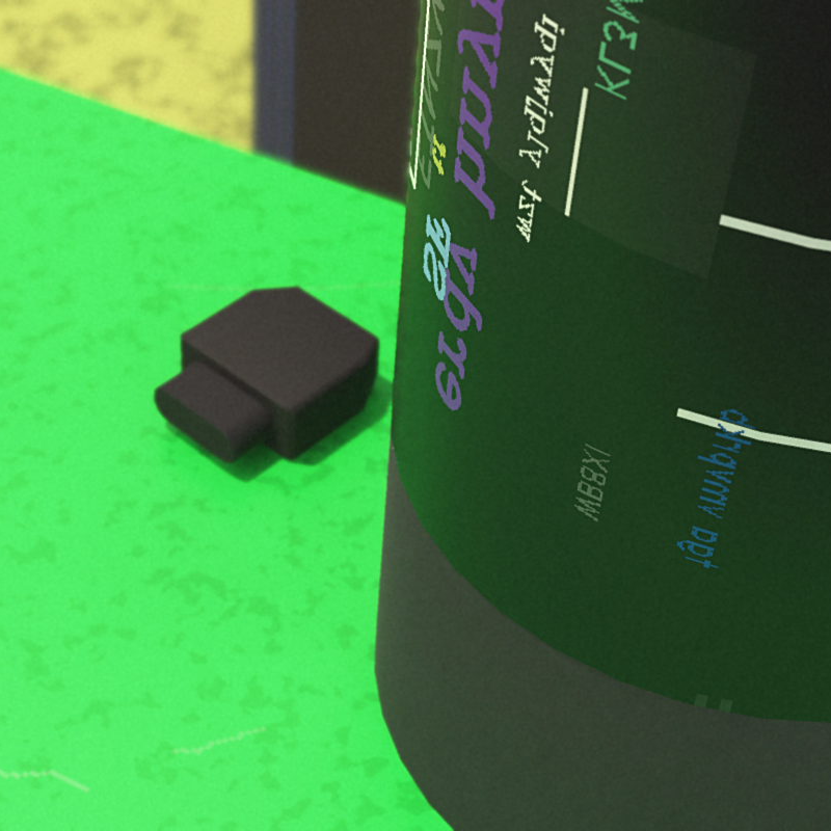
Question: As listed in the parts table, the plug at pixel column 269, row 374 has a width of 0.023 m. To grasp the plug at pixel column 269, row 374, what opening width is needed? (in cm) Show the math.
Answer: Real size ≈ 2.3 cm (your figure)
So the width is 2.3 cm.
